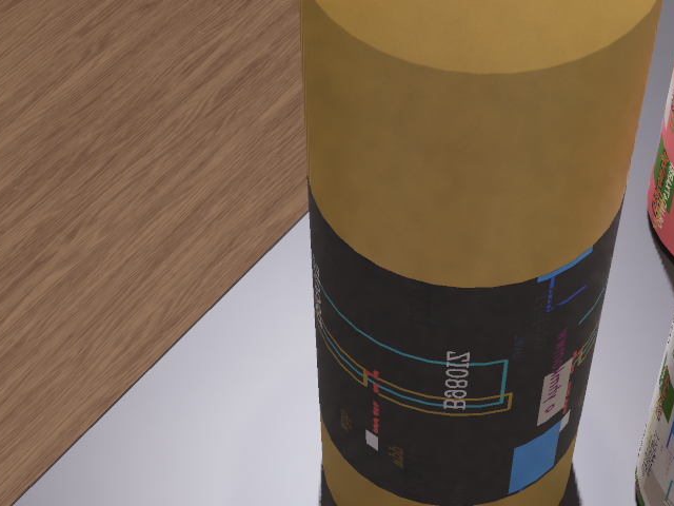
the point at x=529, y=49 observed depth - 32.9cm
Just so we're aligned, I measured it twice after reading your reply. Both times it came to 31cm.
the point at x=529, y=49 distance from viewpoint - 31cm
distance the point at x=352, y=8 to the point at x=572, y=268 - 9.7cm
